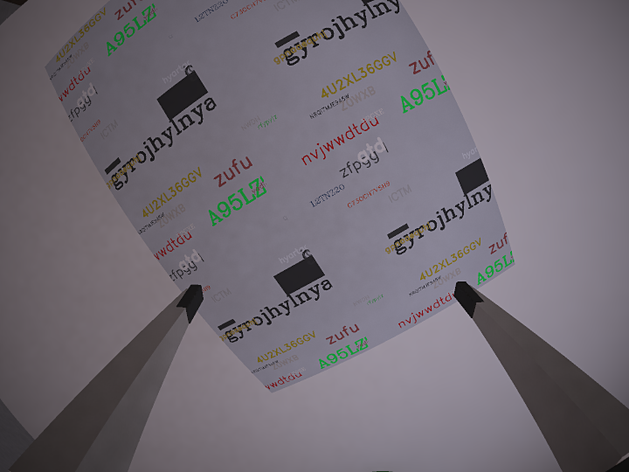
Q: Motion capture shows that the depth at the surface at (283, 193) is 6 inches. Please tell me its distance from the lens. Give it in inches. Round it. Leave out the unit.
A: 6
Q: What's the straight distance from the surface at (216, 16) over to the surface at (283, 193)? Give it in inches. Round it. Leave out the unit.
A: 4
